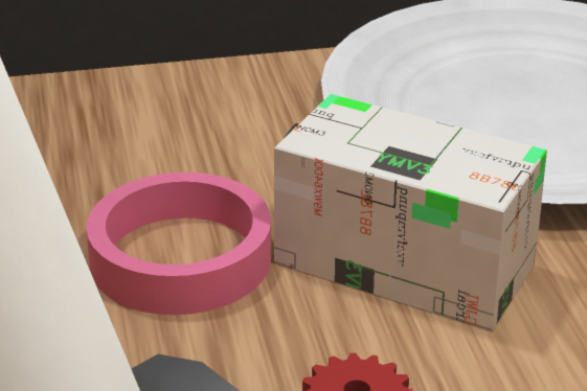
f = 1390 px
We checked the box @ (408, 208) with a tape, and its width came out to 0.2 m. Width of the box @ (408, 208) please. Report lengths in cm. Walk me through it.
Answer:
Physical span ≈ 20.0 cm, as given
There's nothing to calculate: the width is 20.0 cm.
